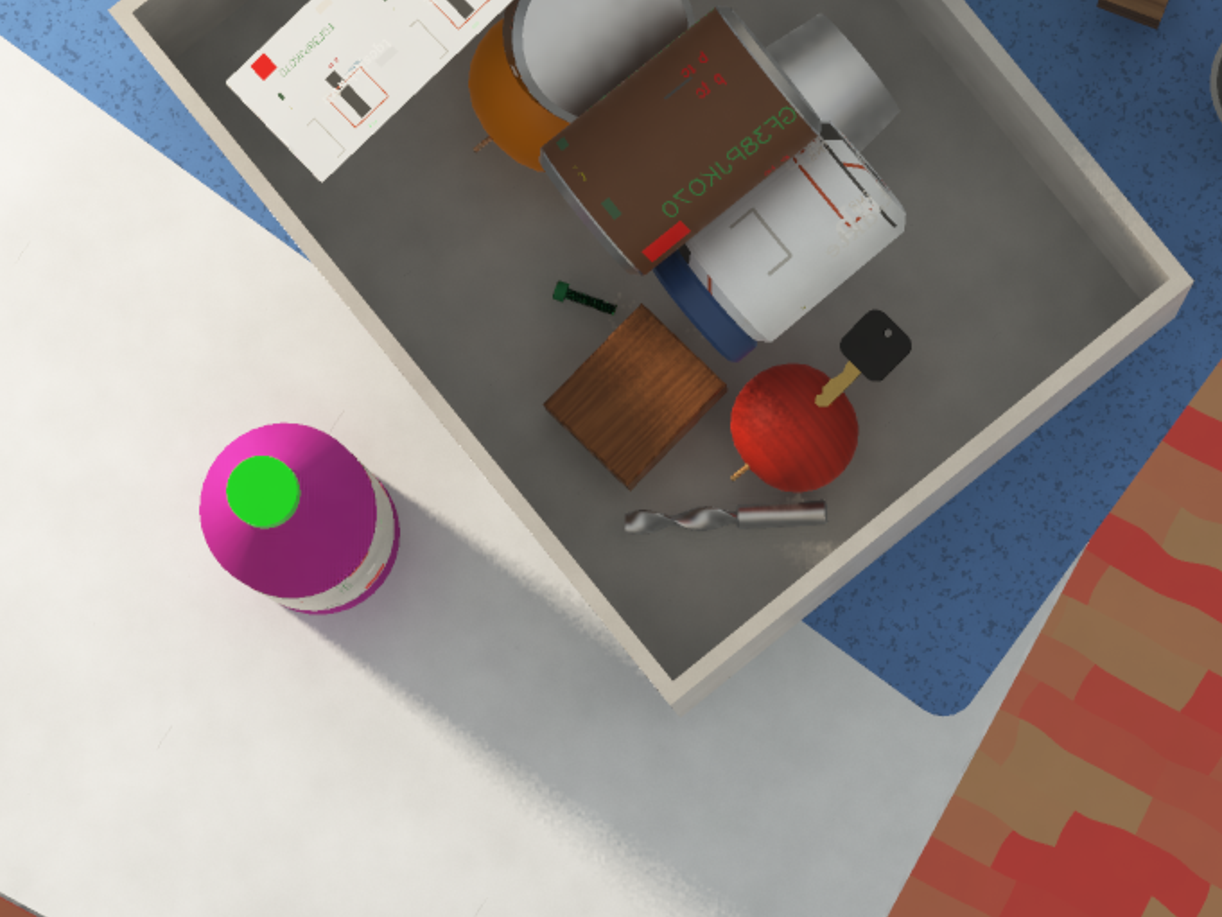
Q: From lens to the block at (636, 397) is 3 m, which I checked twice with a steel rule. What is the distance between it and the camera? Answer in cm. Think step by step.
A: Depth ≈ 300.0 cm, as given
There's nothing to calculate: the depth is 300.0 cm.
